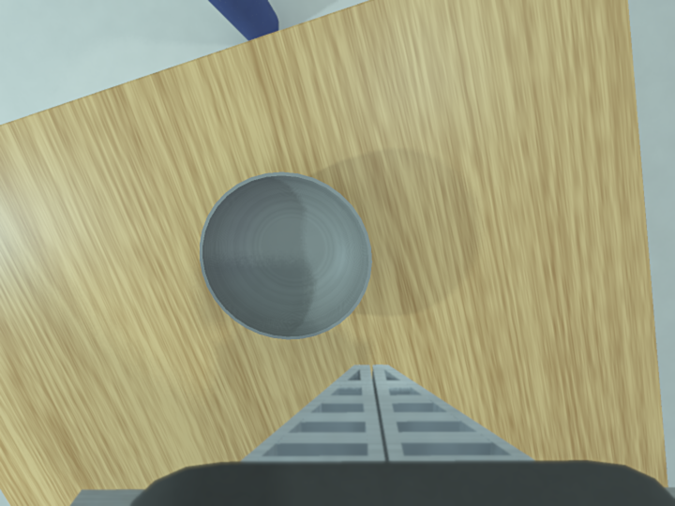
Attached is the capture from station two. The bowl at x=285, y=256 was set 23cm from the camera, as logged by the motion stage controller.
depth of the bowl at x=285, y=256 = 23cm
